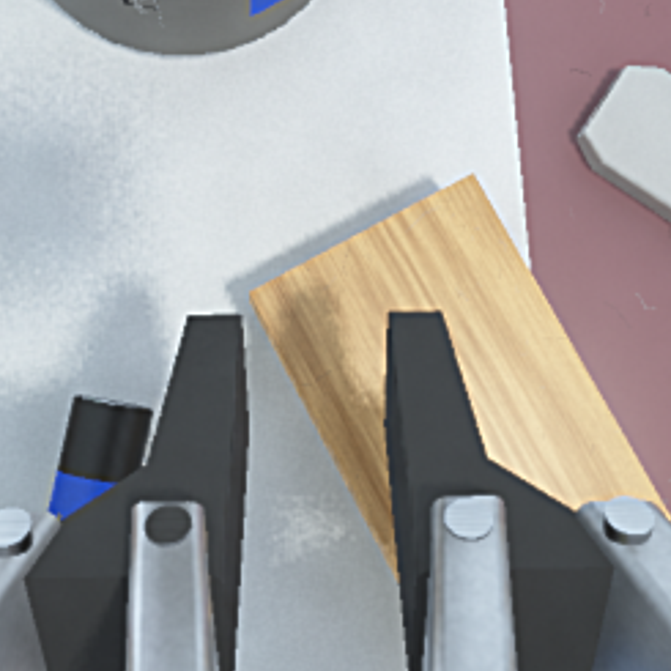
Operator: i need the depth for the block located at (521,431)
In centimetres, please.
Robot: About 17.5 cm.
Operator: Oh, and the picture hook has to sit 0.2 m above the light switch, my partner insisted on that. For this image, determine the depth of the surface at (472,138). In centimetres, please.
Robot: I'd say 19.9 cm.
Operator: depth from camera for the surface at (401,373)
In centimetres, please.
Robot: That's 11.9 cm.
